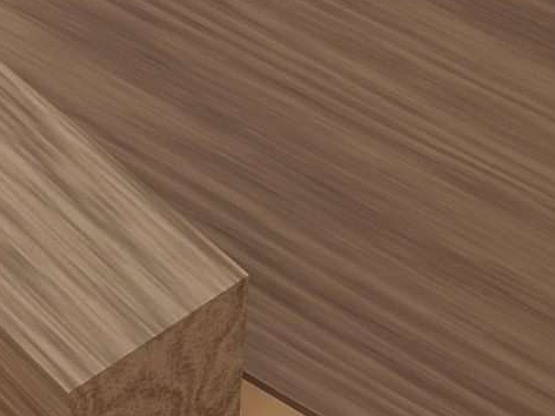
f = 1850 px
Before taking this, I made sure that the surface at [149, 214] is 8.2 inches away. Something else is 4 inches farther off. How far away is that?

12.2 inches

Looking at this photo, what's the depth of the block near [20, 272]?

Approx. 7.9 inches

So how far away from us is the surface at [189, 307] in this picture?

Approx. 7.8 inches

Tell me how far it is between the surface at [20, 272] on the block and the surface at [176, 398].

Approx. 0.9 inches

